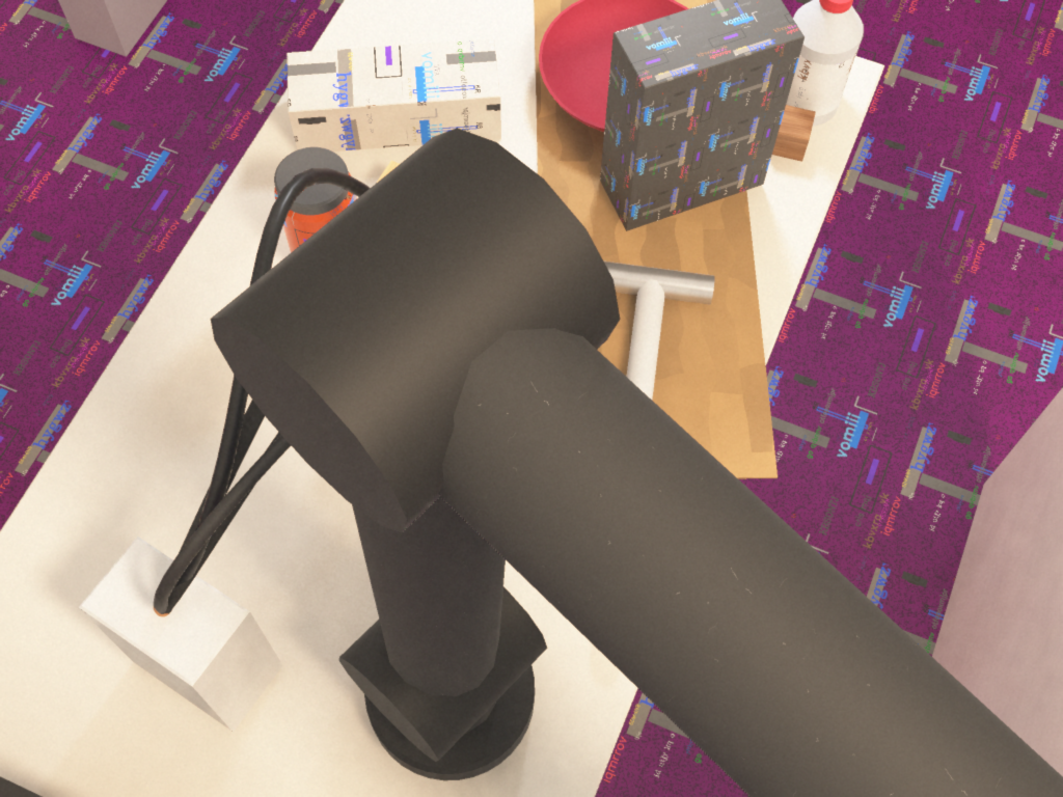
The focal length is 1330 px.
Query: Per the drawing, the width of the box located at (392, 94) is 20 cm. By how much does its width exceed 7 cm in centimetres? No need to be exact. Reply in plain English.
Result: That comes to 13 cm.
